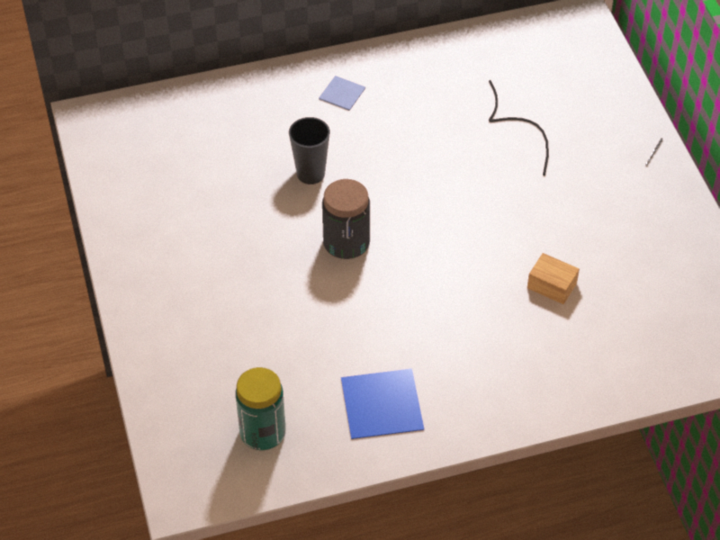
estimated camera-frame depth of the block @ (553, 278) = 2.45 metres
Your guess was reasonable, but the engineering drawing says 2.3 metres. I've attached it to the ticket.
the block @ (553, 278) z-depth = 2.3 metres
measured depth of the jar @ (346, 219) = 2.29 metres
